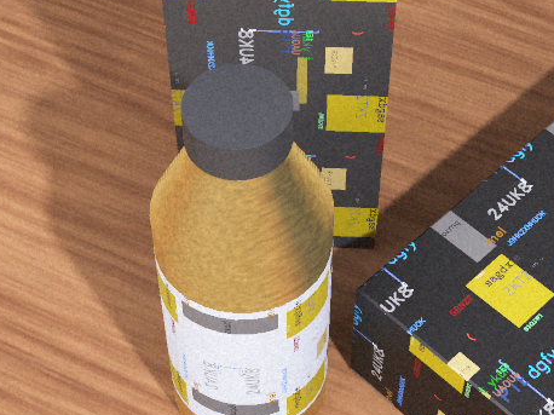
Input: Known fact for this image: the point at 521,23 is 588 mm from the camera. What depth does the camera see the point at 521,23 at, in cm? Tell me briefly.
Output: It's 58.8 cm.
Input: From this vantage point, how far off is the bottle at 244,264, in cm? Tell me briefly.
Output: 38.2 cm.
